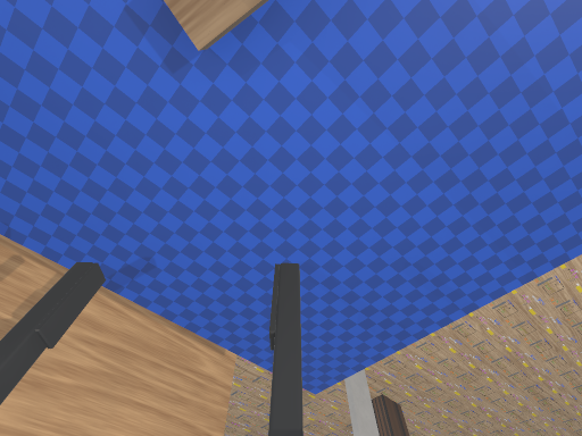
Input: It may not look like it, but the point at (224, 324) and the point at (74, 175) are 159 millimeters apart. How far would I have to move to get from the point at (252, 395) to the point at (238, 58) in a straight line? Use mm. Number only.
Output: 1921
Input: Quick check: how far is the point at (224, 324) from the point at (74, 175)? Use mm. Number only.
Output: 159
